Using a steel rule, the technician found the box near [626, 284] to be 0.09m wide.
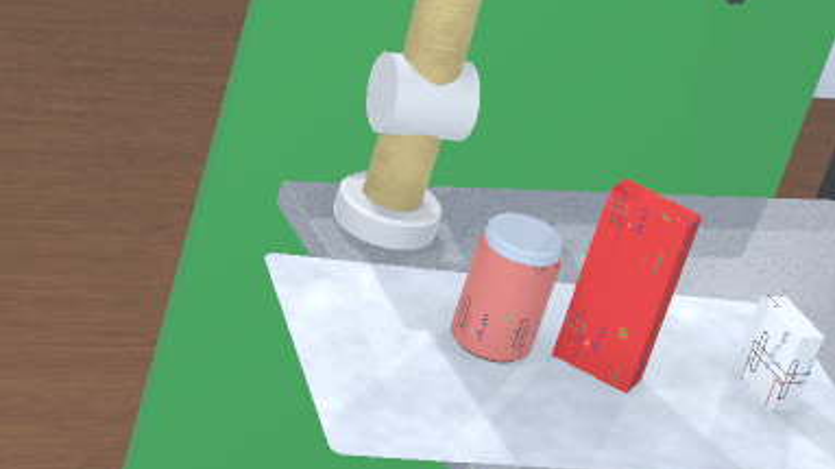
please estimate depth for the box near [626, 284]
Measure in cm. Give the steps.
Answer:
True size ≈ 9.0 cm (your figure)
Edges: (582, 269), (670, 302)
Size in the image = sqrt((670 - 582)^2 + (302 - 269)^2) = 94 px
Focal length ≈ 2340 px
Depth = focal length * true size / size in the image = 2340 * 9.0 / 94 = 224.0 cm
